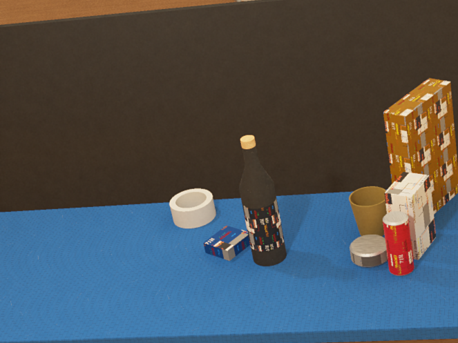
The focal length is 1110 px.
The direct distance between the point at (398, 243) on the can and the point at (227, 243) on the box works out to 0.42 m.
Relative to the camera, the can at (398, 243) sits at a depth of 2.29 m.
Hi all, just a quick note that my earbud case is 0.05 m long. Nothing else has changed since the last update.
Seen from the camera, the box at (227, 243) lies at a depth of 2.51 m.
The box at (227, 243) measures 0.09 m across.
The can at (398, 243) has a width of 0.05 m.
